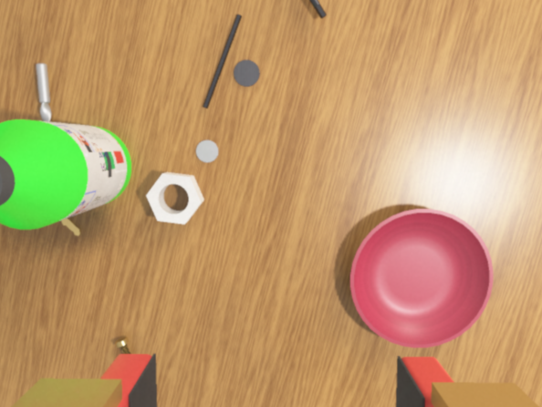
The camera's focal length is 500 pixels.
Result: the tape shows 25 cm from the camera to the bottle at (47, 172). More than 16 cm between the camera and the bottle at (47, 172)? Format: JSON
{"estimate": true}
